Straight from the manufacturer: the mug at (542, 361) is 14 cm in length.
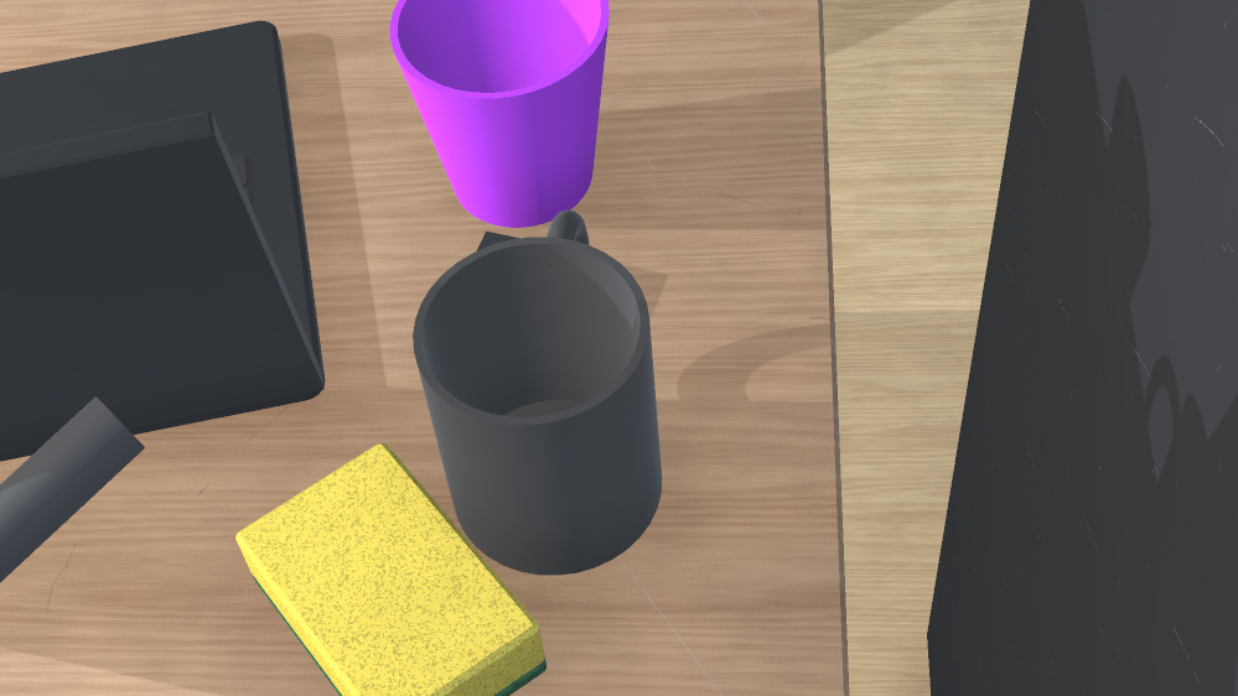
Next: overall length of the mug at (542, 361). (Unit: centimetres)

14 cm end to end.

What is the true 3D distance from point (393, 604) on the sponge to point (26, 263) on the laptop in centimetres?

Straight line: 19.2 cm.

